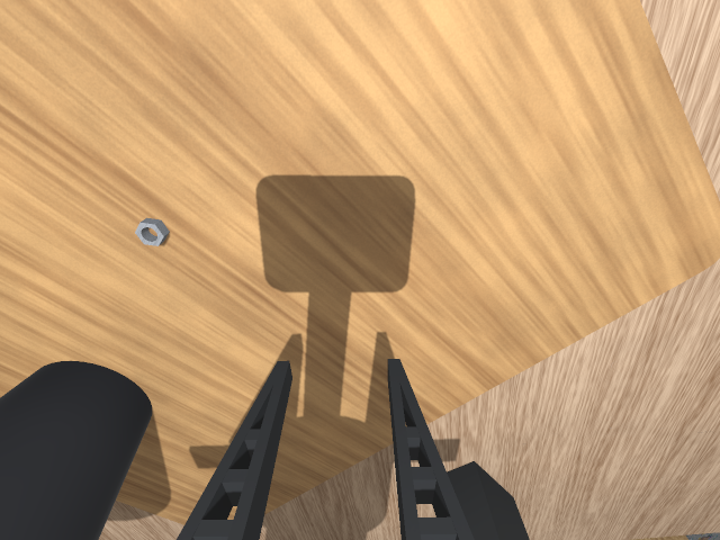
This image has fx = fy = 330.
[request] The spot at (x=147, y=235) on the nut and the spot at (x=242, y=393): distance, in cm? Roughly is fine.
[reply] Taking depth into account, the spot at (x=147, y=235) on the nut and the spot at (x=242, y=393) are 10 centimetres apart.
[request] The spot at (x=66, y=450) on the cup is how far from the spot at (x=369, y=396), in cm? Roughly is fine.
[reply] From the spot at (x=66, y=450) on the cup to the spot at (x=369, y=396) it is 14 centimetres.
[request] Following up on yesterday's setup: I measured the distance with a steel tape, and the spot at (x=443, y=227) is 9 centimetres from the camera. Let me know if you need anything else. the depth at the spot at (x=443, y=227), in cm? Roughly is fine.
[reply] In camera coordinates, the spot at (x=443, y=227) has a depth of 9 centimetres.
